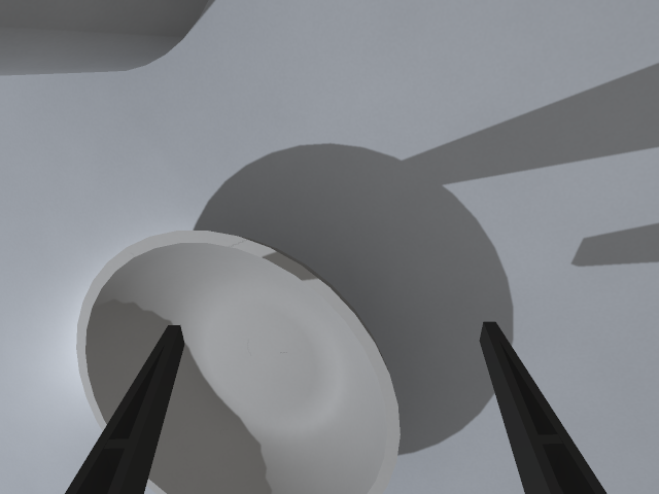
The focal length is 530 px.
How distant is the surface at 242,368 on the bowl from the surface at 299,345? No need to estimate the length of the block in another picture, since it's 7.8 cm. 2.1 cm
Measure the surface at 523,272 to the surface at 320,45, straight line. 7.1 cm
